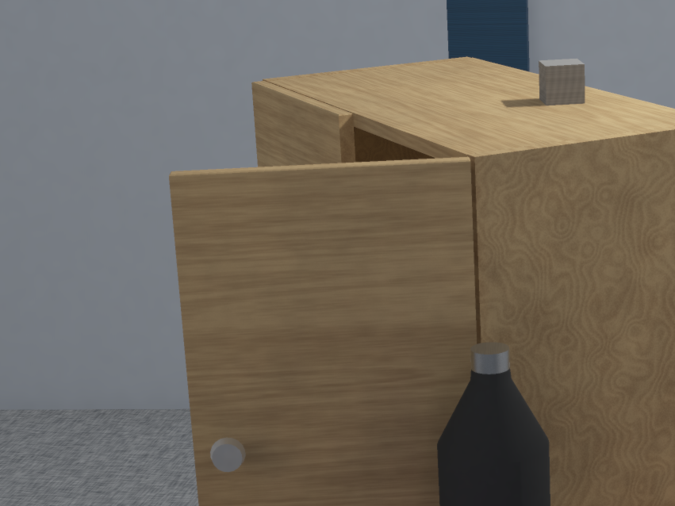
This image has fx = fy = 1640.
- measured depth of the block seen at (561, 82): 1.48 meters
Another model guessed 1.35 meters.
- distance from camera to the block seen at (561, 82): 1.48 meters
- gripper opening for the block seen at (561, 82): 0.04 meters
